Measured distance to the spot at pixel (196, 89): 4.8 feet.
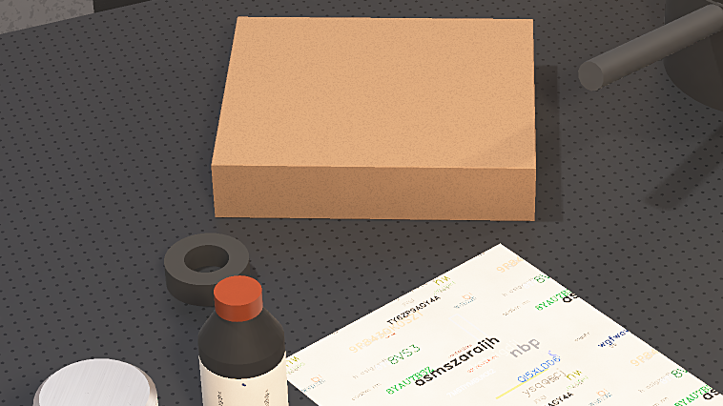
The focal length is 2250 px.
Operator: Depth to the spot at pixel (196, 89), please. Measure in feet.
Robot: 4.8 feet
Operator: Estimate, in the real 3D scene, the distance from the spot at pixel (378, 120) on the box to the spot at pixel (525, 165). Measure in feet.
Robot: about 0.3 feet
